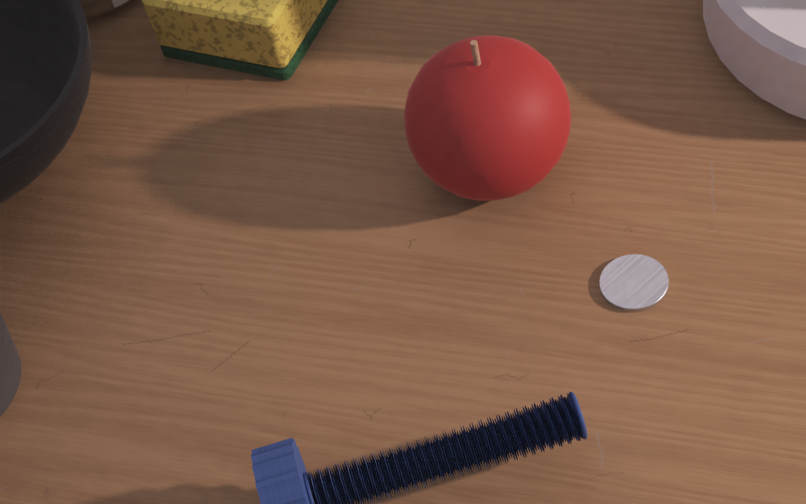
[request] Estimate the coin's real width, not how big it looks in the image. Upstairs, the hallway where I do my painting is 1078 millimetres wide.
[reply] Width-wise, the coin comes in at 24 millimetres.
